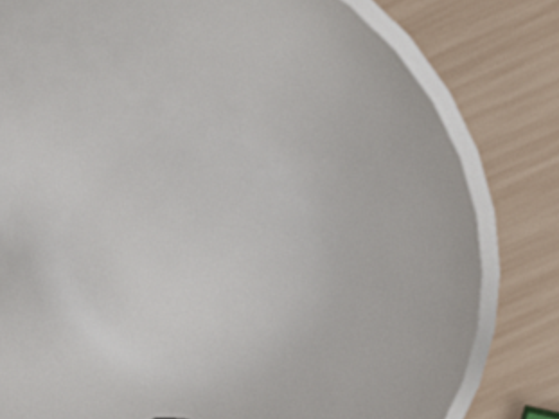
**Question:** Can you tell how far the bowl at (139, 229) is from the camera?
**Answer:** Around 0.142 m.

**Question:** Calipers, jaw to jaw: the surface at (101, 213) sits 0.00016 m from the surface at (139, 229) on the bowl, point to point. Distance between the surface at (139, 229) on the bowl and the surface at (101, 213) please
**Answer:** Roughly 0.009 m. The 0.00016 m figure must have the wrong number or unit.

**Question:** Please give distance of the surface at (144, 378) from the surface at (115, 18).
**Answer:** Around 0.08 m.

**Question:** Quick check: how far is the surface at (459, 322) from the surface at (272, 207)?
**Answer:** Around 0.05 m.

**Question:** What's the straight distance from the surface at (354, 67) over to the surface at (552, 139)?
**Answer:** Around 0.05 m.

